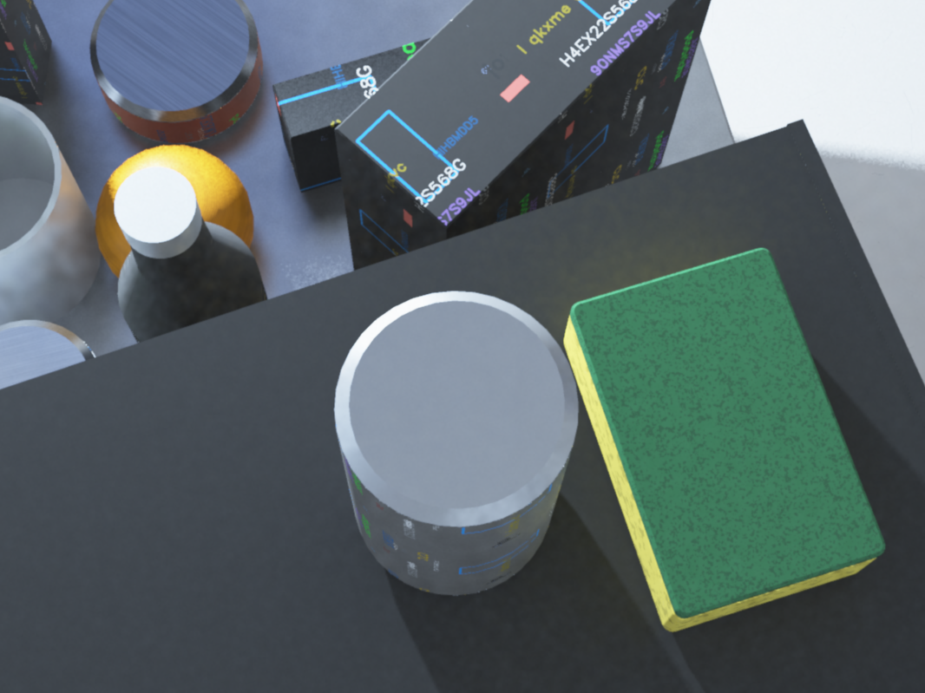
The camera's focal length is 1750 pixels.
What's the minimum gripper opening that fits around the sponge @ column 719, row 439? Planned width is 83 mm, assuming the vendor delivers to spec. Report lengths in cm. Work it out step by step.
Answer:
Depth ≈ 56.7 cm
Opposite edges: (610, 475), (827, 399)
Size in pixels = √((827 − 610)² + (475 − 399)²) = 230 px
True size = depth × size in pixels / focal length = 56.7 × 230 / 1750 = 7.5 cm
